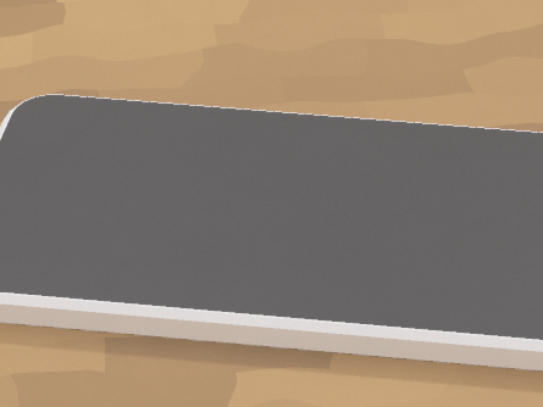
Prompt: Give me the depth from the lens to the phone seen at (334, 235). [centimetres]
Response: 57.7 cm.

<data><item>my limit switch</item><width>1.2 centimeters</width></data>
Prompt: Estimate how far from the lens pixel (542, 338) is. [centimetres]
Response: 54.8 cm.

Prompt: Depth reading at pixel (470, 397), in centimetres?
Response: 54.6 cm.

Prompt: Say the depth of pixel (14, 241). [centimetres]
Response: 57.9 cm.

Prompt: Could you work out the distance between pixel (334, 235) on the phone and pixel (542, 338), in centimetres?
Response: 5.5 cm.

